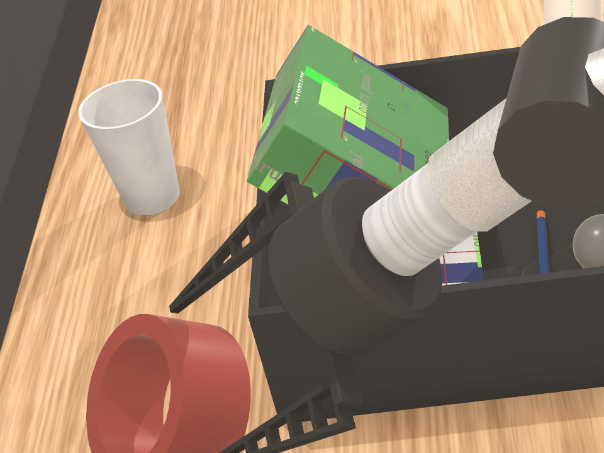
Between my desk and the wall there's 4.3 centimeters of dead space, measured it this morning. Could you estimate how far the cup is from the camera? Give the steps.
Real size ≈ 12.8 cm
Edge pixels: (110, 83), (171, 205)
Size in the image = √((171 - 110)² + (205 - 83)²) = 136 px
Focal length ≈ 1190 px
Distance = focal length · real size / size in the image = 1190 · 12.8 / 136 = 112.0 cm
